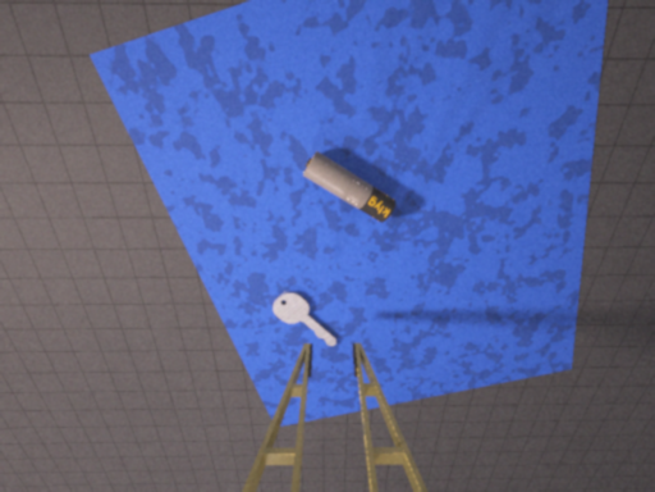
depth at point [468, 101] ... 5.4 inches.
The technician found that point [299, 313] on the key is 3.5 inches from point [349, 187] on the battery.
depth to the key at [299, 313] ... 7.1 inches.
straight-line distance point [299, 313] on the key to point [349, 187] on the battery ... 3.5 inches.
